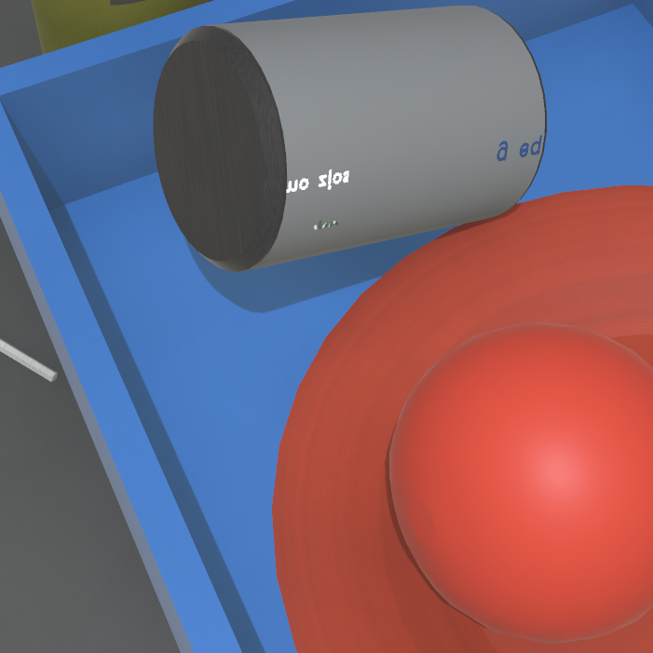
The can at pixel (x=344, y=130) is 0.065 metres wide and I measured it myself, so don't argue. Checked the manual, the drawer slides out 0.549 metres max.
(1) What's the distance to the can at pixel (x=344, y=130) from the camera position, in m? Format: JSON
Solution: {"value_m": 0.291}
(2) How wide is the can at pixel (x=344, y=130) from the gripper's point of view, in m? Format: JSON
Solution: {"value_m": 0.065}
